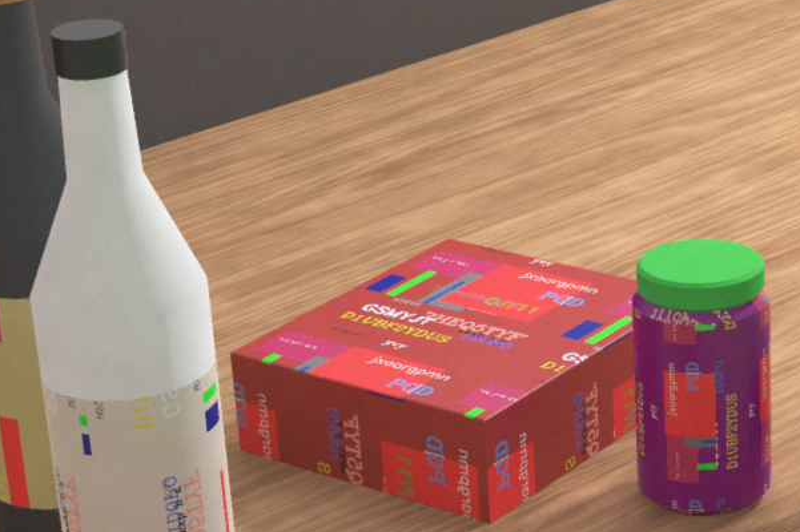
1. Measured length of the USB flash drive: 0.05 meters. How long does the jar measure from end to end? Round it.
Somewhere around 0.14 meters.
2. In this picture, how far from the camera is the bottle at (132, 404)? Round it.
It's 1.11 meters away.
